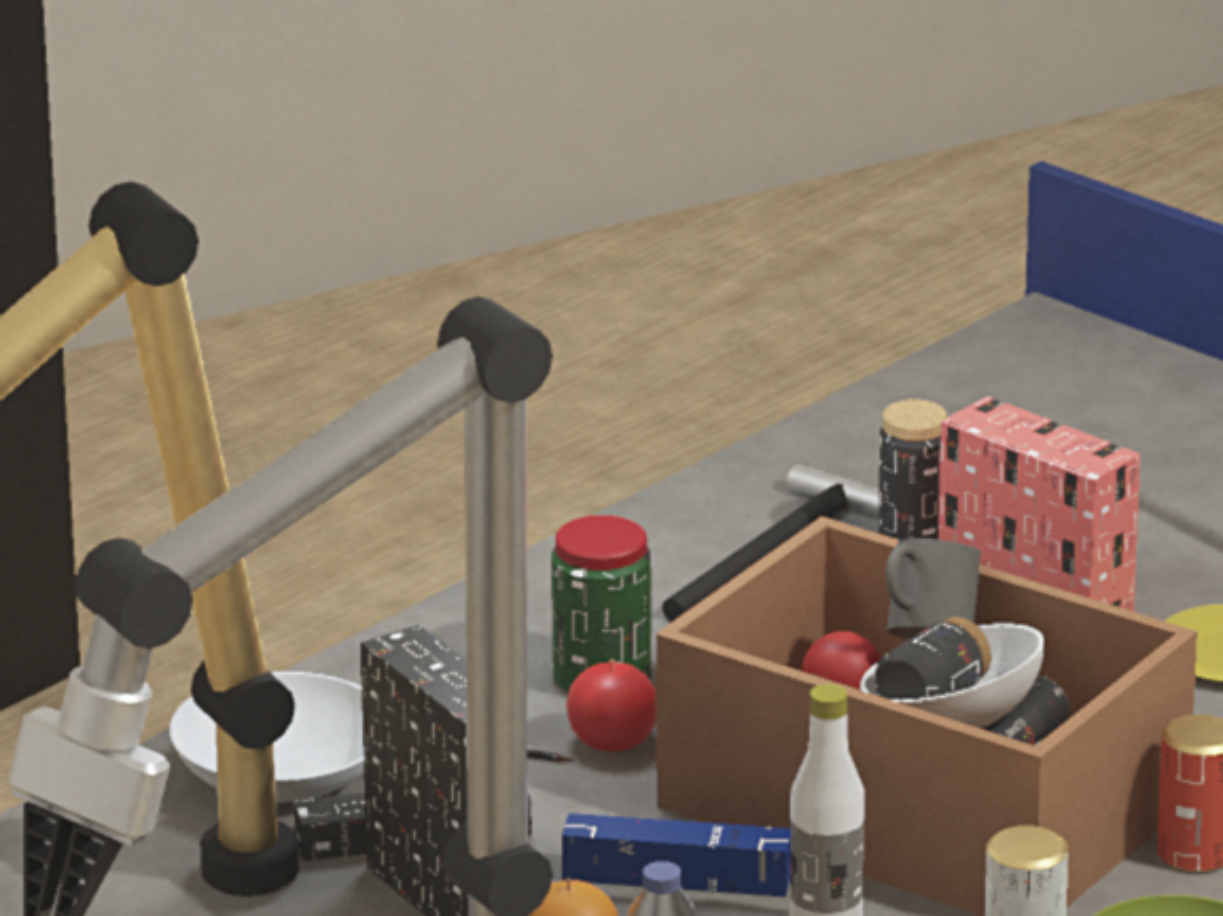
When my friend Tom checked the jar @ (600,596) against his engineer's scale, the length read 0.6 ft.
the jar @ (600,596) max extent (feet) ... 0.6
